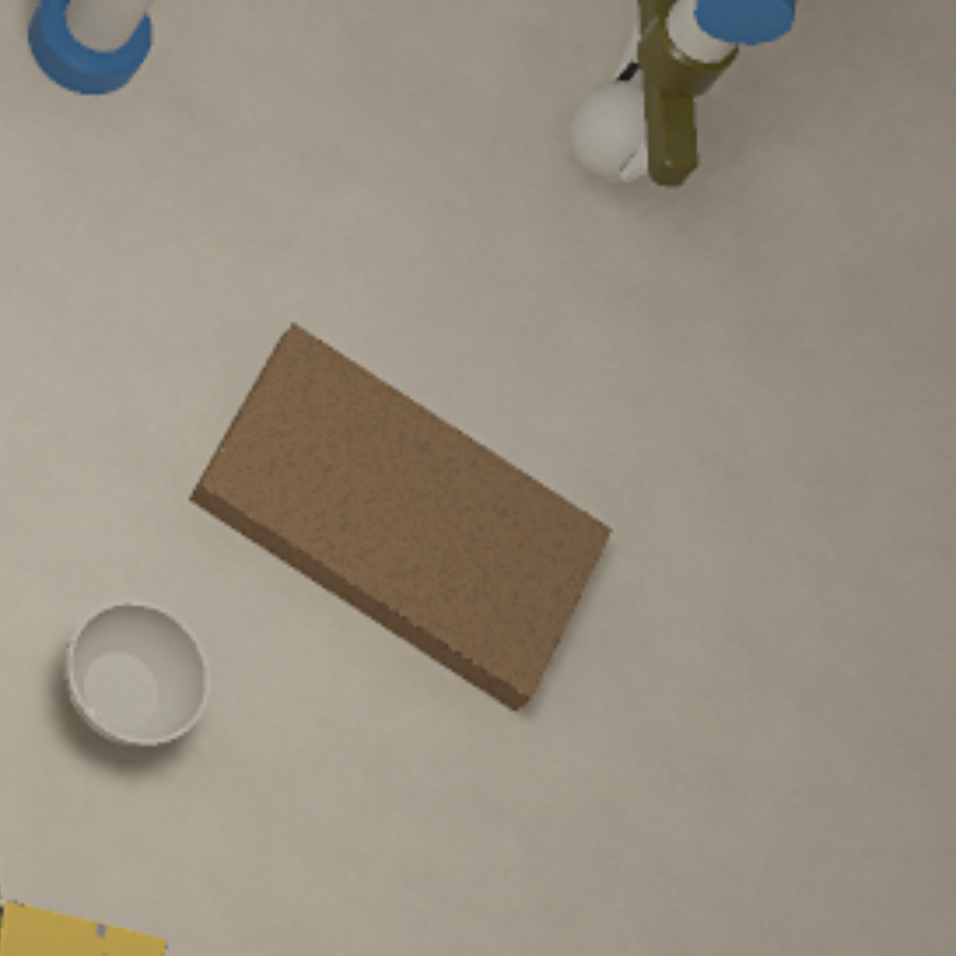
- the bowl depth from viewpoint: 7.1 feet.
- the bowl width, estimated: 0.3 feet.
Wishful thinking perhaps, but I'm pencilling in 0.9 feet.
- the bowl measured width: 0.3 feet.
